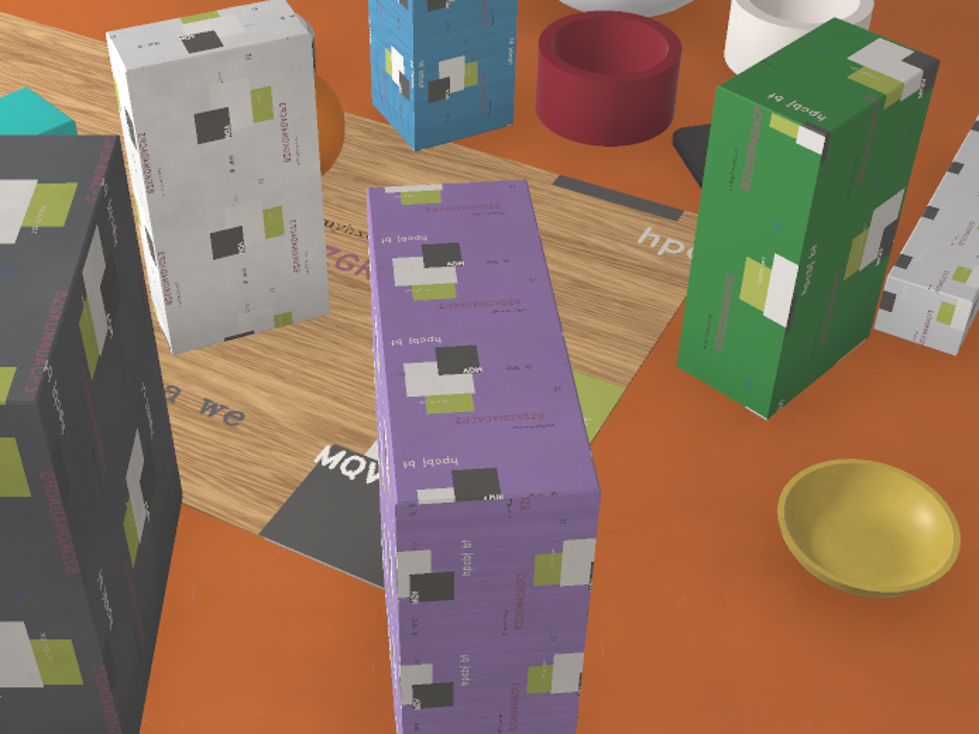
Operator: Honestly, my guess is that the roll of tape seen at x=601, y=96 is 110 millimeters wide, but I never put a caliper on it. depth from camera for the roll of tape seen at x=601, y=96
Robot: Roughly 907 millimeters
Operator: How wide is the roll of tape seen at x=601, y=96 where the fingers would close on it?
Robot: Roughly 89 millimeters
